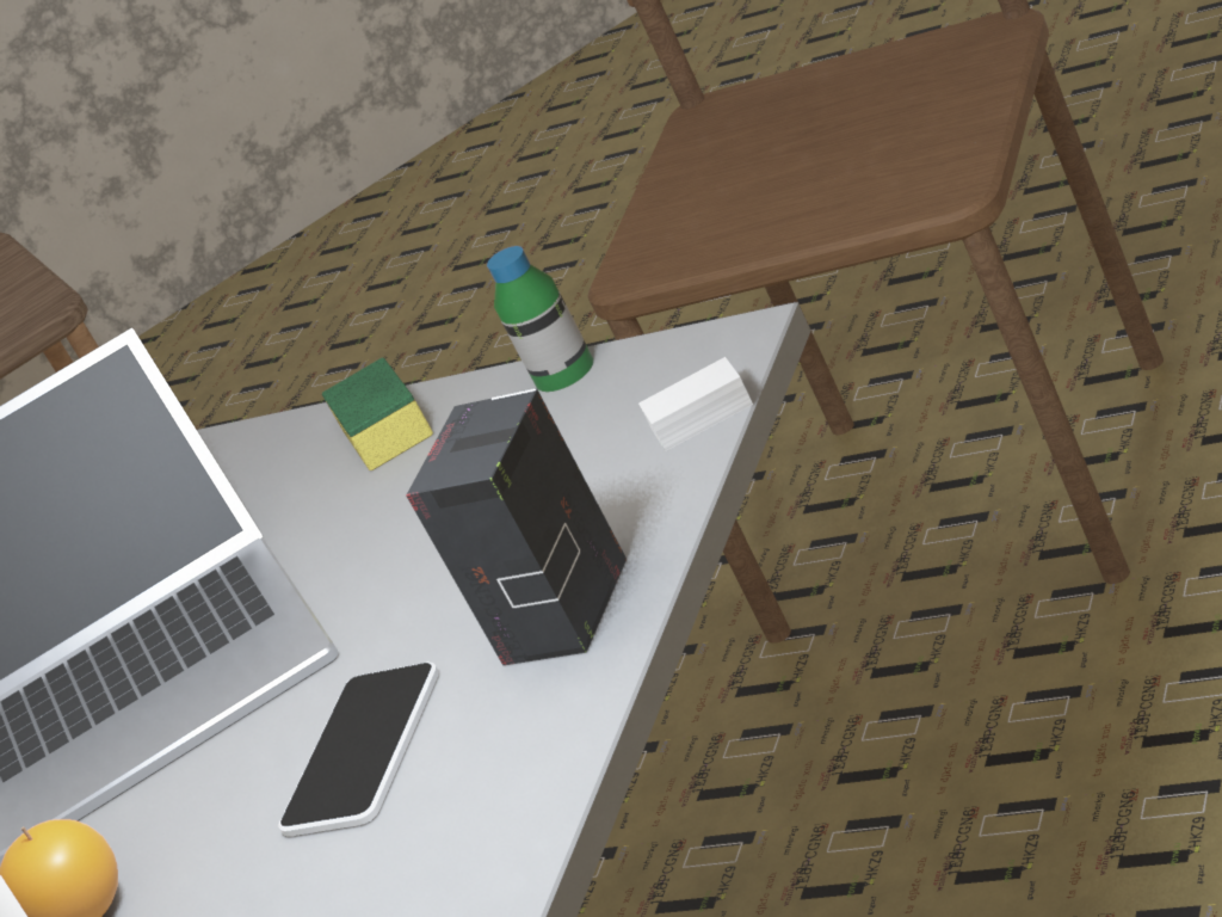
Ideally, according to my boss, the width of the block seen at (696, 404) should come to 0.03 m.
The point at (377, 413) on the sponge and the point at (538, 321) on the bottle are 0.15 m apart.
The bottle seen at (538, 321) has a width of 0.05 m.
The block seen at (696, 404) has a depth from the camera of 1.9 m.
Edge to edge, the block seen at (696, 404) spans 0.04 m.
